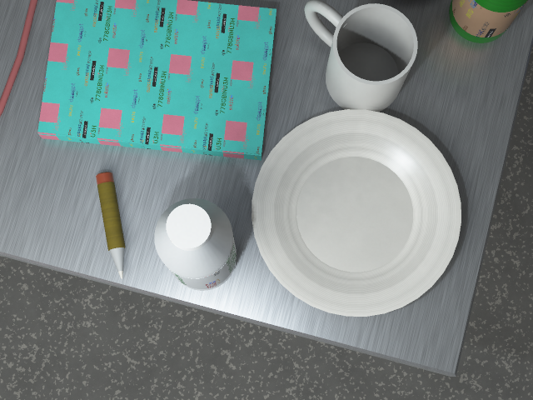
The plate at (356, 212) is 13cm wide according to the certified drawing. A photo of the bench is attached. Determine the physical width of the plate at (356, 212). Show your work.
Actual span = 13.0 cm, as given
So the width is 13.0 cm.
